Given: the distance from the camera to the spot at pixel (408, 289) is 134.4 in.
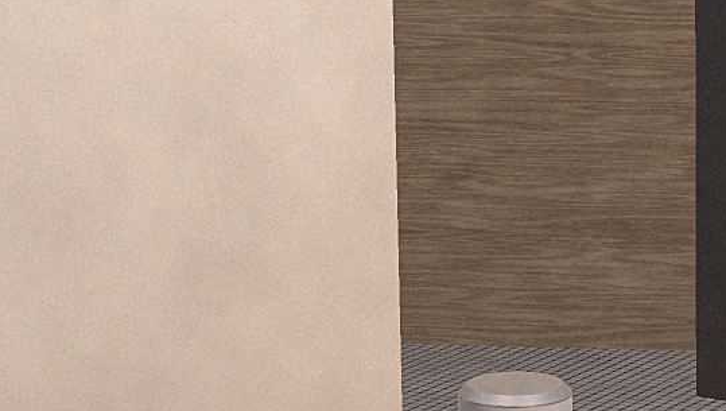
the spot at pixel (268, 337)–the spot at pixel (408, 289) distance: 104.8 in
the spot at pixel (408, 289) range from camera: 134.4 in
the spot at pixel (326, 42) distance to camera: 29.9 in
